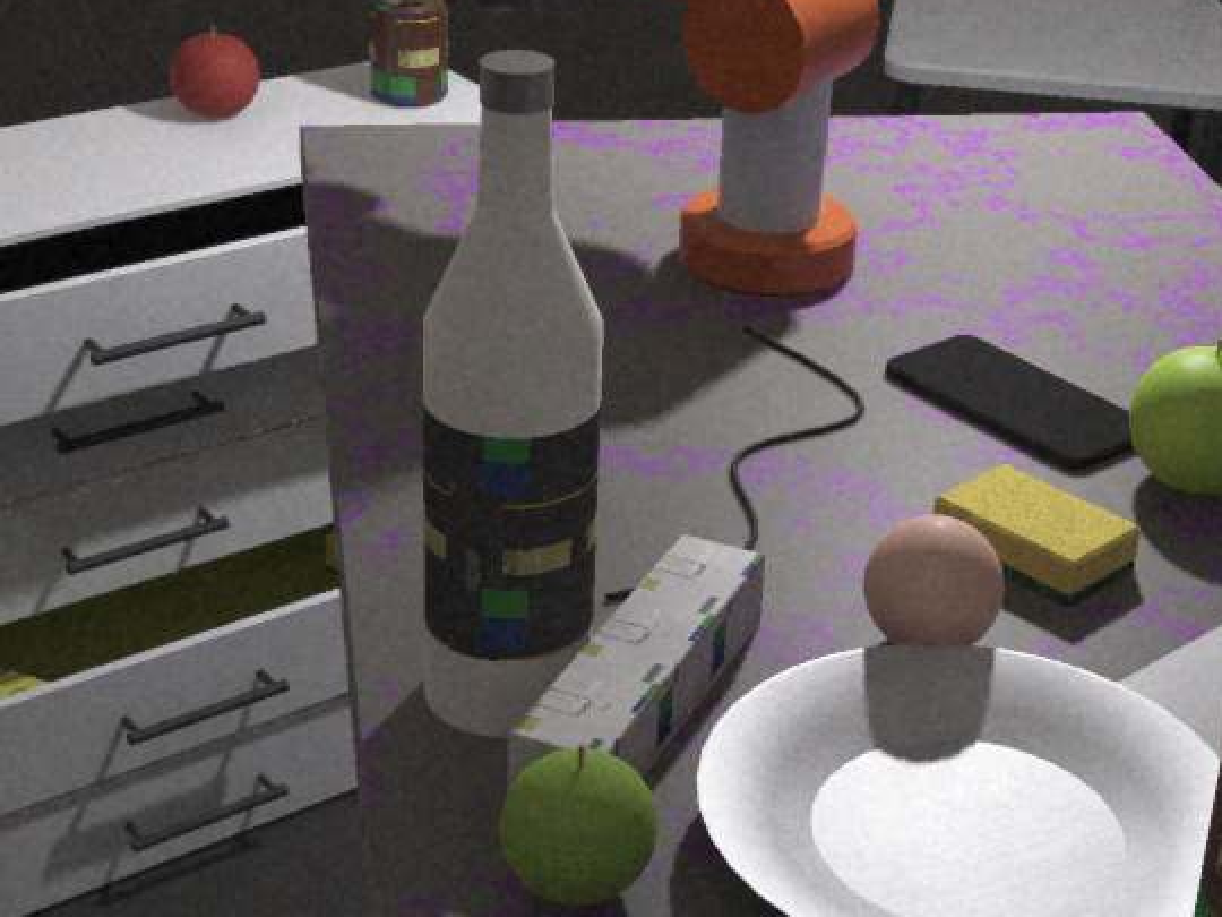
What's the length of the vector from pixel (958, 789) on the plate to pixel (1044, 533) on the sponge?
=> 19.9 centimeters.
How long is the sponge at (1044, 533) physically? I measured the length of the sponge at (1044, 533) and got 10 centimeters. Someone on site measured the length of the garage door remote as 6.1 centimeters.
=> 10 centimeters.
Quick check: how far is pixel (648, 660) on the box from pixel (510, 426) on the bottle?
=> 13.2 centimeters.
